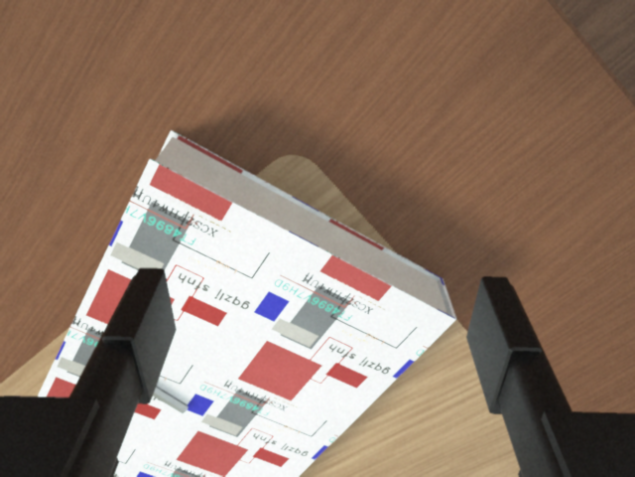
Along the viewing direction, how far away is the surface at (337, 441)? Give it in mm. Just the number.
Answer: 319
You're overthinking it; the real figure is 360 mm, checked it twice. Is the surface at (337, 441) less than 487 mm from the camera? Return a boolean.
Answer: true
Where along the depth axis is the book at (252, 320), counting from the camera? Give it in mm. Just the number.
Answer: 254
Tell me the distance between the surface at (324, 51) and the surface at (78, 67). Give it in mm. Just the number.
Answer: 110
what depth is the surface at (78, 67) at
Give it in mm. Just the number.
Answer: 224
